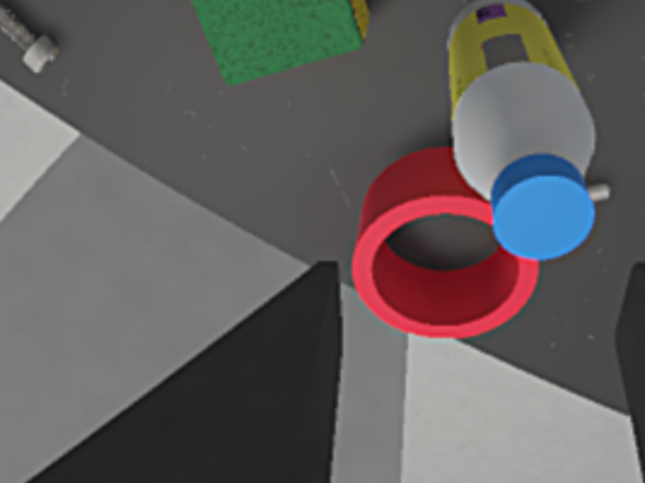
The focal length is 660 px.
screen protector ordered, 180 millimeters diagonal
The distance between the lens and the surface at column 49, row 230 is 757 millimeters.
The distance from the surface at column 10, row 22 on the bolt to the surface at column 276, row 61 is 163 millimeters.
